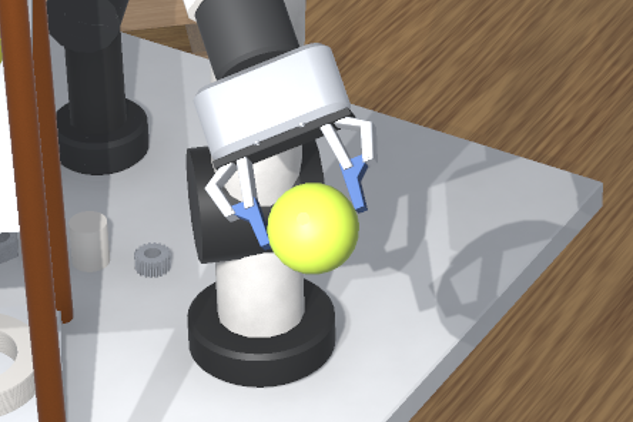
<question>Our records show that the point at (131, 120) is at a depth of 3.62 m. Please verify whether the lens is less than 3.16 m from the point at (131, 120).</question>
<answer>no</answer>
